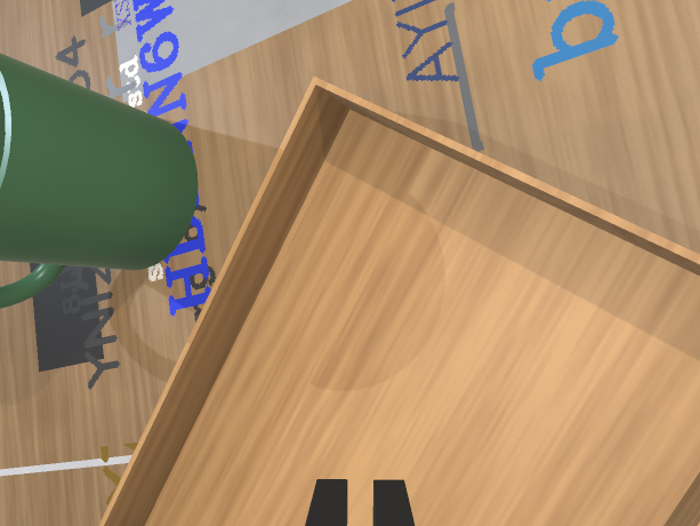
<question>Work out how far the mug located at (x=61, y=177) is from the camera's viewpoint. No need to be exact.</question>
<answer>20cm</answer>
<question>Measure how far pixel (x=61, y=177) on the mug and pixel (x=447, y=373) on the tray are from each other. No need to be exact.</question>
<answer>16cm</answer>
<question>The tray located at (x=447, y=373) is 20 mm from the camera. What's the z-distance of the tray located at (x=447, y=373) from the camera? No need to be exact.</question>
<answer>It looks closer to 20cm, so I'd double-check that 20 mm.</answer>
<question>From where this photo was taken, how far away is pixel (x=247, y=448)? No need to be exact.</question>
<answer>24cm</answer>
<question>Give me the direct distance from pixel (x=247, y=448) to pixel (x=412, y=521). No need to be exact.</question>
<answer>11cm</answer>
